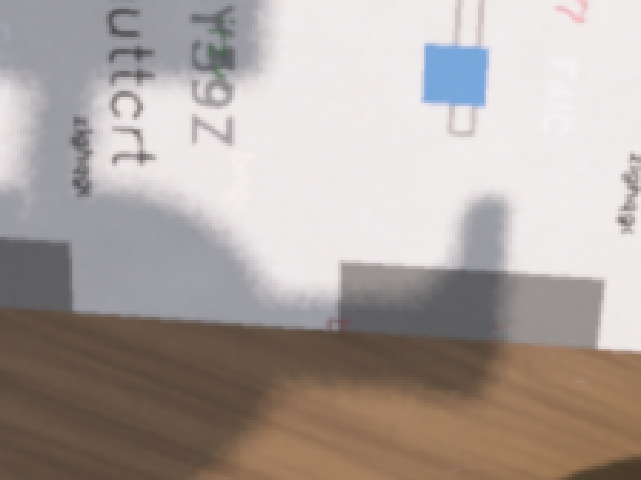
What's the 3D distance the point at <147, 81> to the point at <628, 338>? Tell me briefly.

Around 14.8 centimetres, point to point.

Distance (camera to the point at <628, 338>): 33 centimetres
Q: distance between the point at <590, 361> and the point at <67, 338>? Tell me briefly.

I get 14.8 centimetres.

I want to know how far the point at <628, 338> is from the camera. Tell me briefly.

It's 33 centimetres.

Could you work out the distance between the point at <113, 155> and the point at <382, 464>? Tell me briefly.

I get 11.7 centimetres.

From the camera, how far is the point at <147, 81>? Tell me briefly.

The camera is 32.4 centimetres from the point at <147, 81>.

